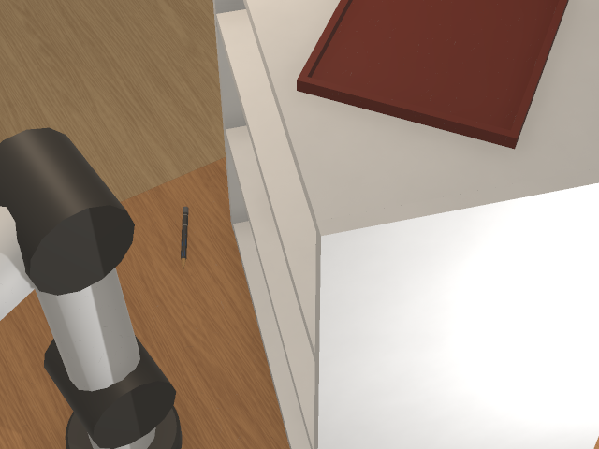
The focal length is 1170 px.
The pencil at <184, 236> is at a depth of 1.615 metres.
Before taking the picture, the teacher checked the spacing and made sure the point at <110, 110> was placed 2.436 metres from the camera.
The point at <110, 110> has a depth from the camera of 2.436 metres.
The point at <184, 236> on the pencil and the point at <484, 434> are 0.528 metres apart.
